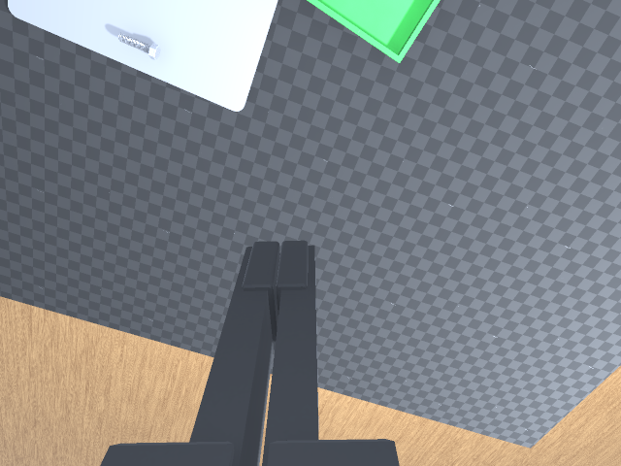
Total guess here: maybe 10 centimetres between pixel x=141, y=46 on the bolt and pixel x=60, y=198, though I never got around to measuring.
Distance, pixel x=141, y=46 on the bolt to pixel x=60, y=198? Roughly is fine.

Just about 22 centimetres.

